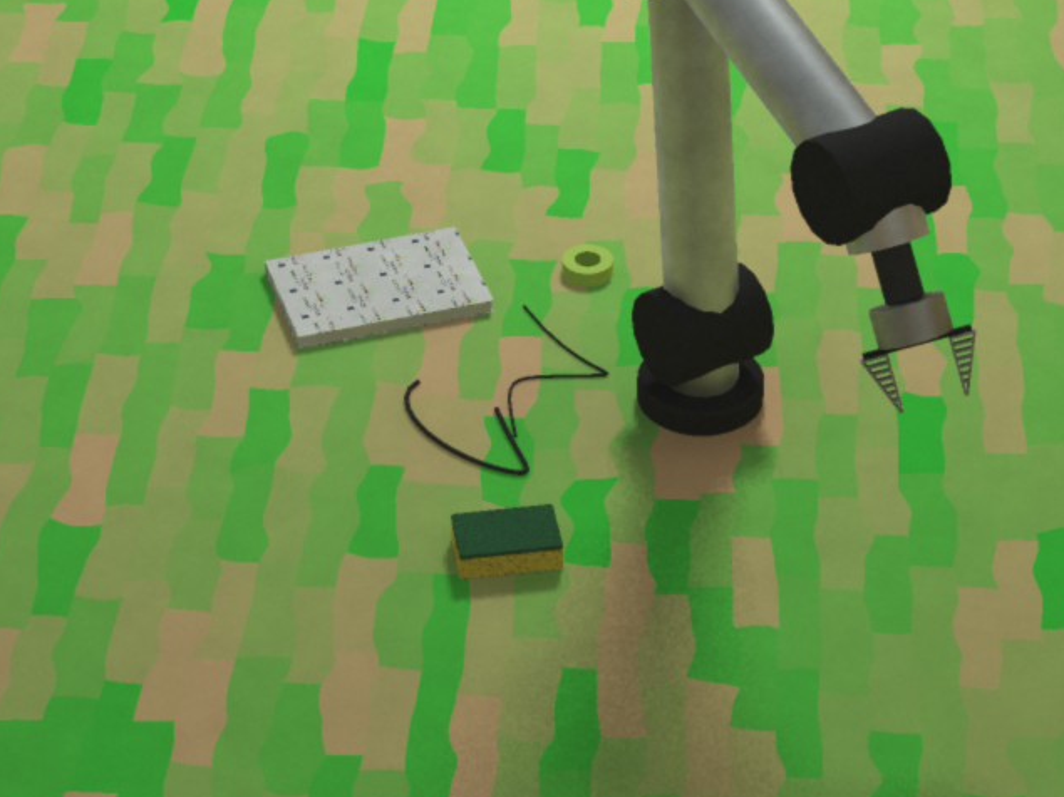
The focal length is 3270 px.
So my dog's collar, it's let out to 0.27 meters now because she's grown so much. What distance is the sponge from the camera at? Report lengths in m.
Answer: That's 3.45 meters.
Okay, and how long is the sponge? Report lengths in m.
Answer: It comes to about 0.11 meters.
